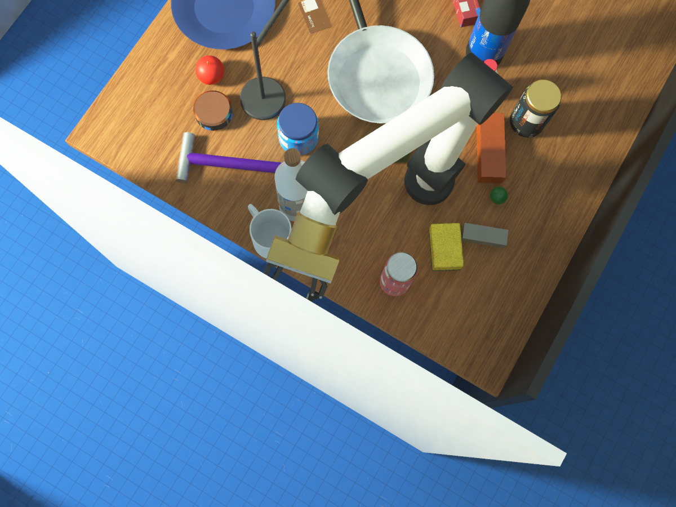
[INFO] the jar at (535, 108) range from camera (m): 1.6
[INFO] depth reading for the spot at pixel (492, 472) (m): 2.4
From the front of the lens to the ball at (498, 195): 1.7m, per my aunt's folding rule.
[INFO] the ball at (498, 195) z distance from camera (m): 1.7
